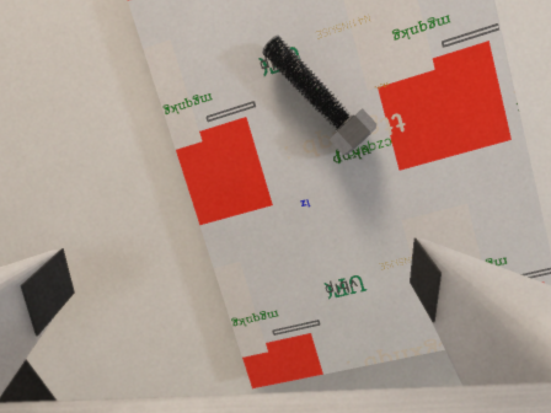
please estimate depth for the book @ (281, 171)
16.8 centimeters, roughly.
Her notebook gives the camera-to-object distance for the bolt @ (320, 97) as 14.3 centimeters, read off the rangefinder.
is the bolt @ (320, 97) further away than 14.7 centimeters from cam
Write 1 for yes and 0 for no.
0
